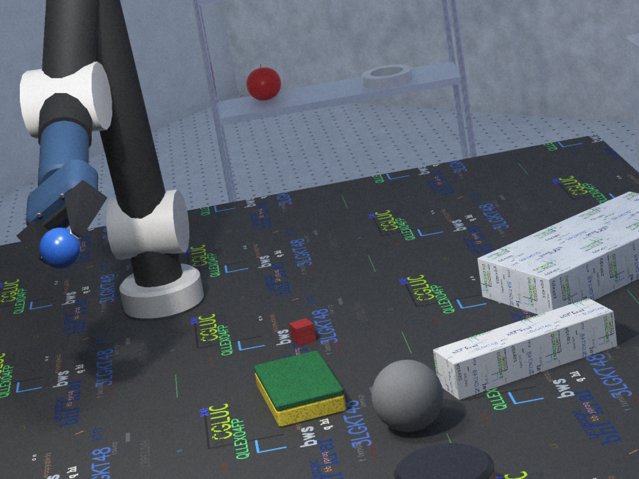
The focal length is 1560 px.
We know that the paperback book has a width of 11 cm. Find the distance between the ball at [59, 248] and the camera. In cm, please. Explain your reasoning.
Actual size ≈ 3.7 cm
Edge pixels: (45, 262), (73, 236)
Size in pixels = √((73 - 45)² + (262 - 236)²) = 38 px
Depth = focal length × actual size / size in pixels = 1560 × 3.7 / 38 = 151.9 cm
